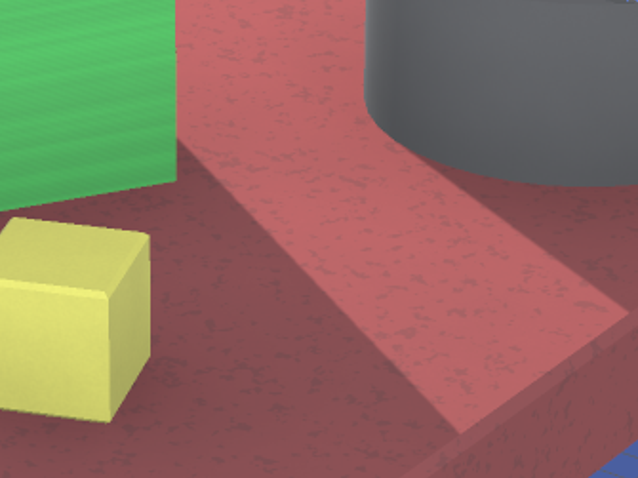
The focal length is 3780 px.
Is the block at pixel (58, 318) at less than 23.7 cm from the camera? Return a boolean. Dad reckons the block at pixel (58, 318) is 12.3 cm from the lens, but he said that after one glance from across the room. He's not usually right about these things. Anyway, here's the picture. false
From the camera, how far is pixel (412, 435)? 67.5 cm
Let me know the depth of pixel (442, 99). 77.1 cm
